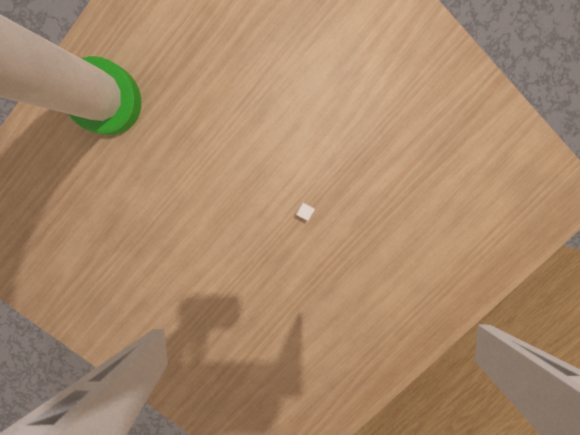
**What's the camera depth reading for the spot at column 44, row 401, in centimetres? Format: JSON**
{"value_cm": 133.8}

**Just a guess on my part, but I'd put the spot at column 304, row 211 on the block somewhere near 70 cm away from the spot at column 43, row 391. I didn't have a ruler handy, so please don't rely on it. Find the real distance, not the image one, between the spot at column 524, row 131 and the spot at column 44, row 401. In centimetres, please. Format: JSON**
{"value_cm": 209.8}

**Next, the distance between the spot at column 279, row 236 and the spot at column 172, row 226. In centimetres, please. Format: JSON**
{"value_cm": 15.1}

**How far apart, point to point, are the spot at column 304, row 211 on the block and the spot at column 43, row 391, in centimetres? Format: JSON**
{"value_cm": 180}

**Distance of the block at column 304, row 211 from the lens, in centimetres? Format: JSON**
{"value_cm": 35.7}

